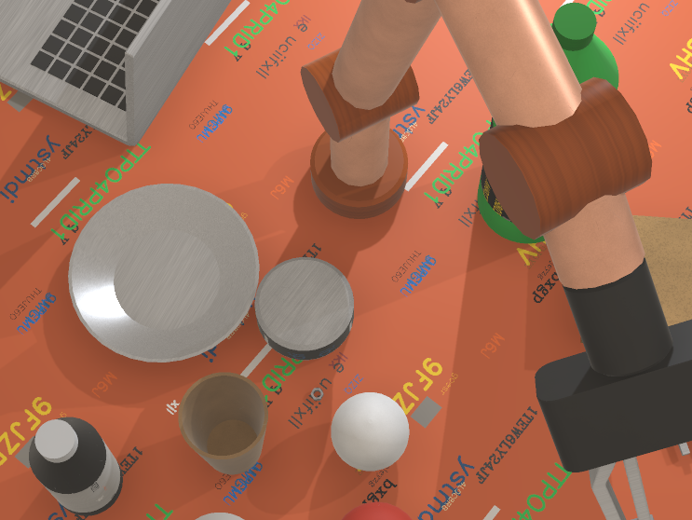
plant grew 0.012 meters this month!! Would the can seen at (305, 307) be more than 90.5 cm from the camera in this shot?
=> yes
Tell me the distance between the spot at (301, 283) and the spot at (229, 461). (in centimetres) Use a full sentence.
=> The distance from the spot at (301, 283) to the spot at (229, 461) is 18.1 cm.
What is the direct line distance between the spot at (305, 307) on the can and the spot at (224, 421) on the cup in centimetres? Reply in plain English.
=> Straight-line distance, the spot at (305, 307) on the can to the spot at (224, 421) on the cup: 11.8 cm.
